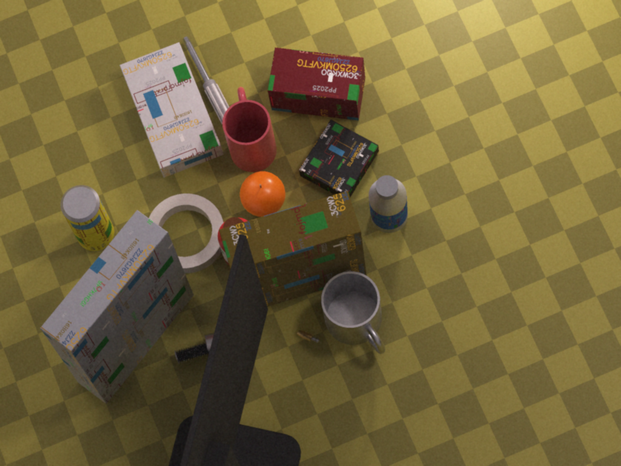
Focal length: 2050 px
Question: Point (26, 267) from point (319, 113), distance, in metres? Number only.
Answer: 0.46

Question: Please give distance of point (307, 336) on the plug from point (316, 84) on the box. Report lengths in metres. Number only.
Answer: 0.35

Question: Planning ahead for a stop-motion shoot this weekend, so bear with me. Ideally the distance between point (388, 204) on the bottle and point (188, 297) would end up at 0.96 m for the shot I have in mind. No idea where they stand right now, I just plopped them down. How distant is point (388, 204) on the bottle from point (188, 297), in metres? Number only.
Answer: 0.31

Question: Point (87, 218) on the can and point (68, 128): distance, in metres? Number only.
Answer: 0.23

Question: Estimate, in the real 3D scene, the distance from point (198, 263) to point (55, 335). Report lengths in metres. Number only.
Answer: 0.34

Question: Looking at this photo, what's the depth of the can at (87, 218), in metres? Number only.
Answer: 2.73

